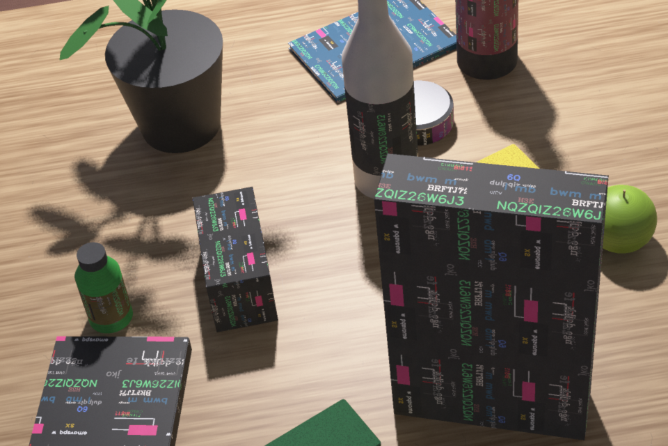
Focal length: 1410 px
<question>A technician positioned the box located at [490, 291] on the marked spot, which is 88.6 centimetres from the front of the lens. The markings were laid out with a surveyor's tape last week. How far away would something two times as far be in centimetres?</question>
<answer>177.2 centimetres</answer>
